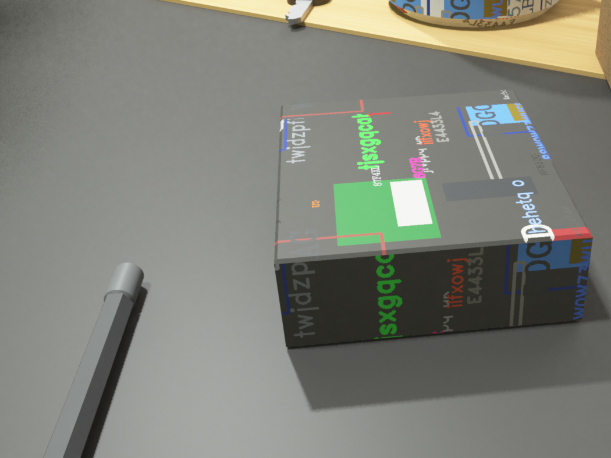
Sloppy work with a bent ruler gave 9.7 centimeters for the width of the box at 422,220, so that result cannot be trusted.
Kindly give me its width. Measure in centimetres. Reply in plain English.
About 7.3 centimeters across.
